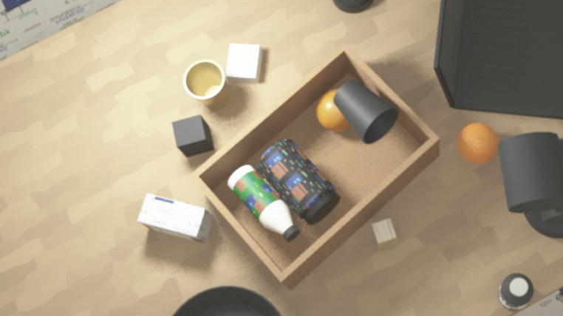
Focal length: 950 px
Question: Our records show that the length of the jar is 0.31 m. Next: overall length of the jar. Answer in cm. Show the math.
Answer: Real size = 31.0 cm (from the question)
There's nothing to calculate: the length is 31.0 cm.
